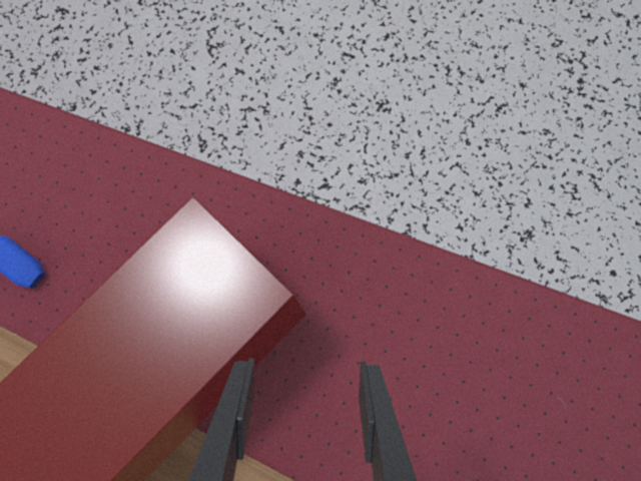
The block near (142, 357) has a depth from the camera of 0.207 m.
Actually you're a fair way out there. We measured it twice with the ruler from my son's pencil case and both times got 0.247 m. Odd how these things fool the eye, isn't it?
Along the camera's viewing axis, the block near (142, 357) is 0.247 m out.
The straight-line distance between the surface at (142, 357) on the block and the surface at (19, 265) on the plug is 0.137 m.
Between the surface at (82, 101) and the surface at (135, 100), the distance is 0.123 m.
